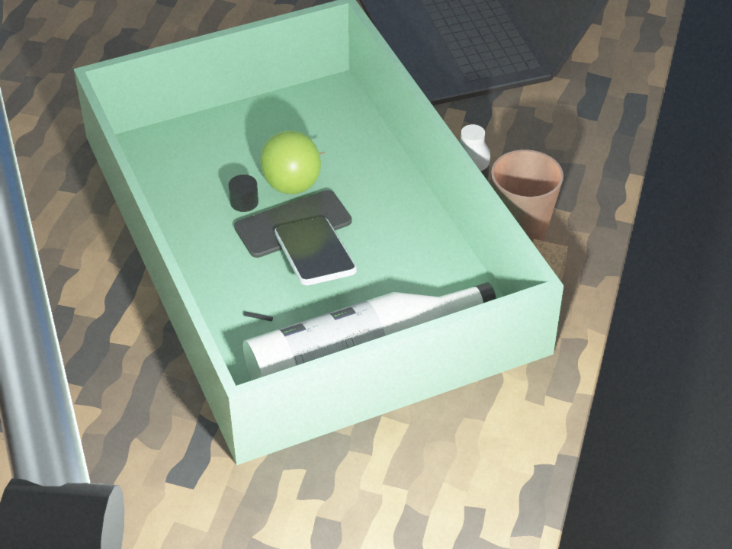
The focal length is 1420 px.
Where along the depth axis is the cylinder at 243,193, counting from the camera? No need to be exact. 1.8 metres
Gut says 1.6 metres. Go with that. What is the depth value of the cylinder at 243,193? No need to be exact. 1.8 metres
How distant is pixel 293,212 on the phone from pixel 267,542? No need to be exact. 0.5 metres
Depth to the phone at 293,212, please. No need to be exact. 1.8 metres
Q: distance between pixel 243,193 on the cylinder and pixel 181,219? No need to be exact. 0.1 metres
